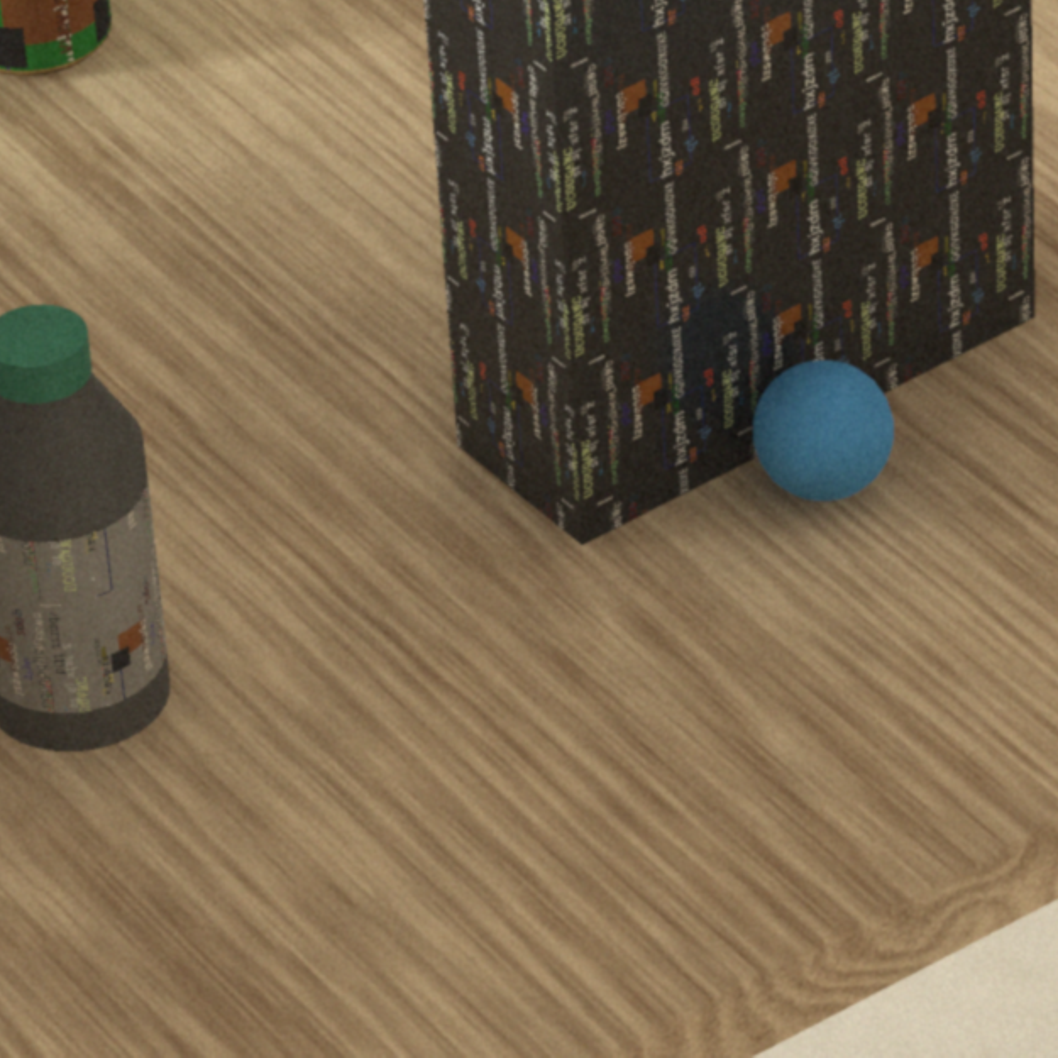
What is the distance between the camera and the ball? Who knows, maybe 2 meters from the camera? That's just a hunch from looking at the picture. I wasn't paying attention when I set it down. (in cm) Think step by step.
Actual size: about 4.2 cm
Endpoints: (754, 430), (892, 430)
Size in the image = 892 - 754 = 138 px
Focal length: about 6800 px
Depth = focal length * actual size / size in the image = 6800 * 4.2 / 138 = 207.0 cm
